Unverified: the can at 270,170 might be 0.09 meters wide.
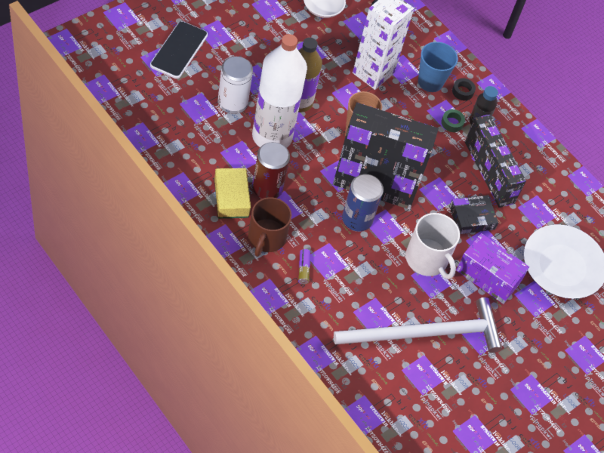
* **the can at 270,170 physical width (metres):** 0.06
